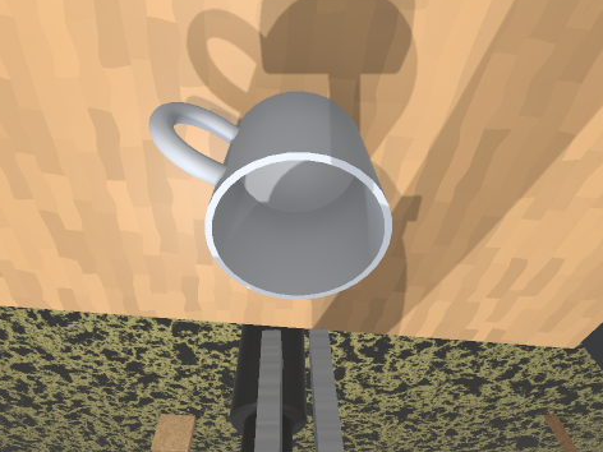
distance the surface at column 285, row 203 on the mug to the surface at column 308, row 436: 274.2 cm
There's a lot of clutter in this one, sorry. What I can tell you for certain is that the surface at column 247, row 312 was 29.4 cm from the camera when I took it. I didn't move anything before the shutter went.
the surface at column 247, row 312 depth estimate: 29.4 cm
